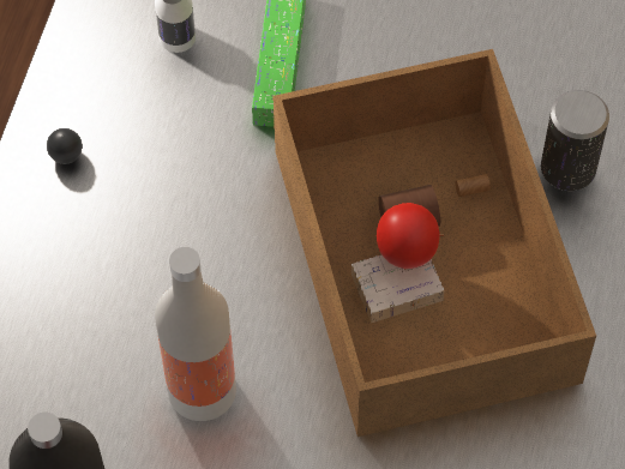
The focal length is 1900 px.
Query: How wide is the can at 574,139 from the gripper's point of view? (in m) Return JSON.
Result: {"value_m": 0.06}
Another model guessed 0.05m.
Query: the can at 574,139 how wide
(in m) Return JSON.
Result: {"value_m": 0.06}
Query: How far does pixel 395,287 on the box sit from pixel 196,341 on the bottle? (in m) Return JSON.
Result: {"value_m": 0.31}
